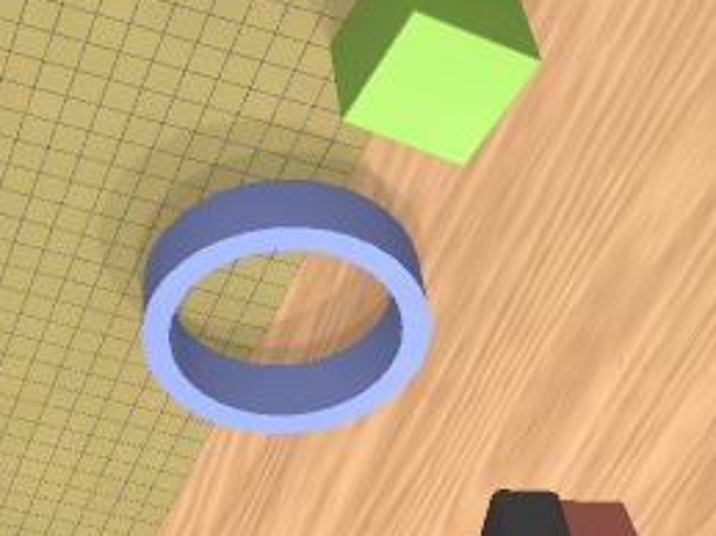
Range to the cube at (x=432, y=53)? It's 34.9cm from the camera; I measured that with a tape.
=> 34.9cm.
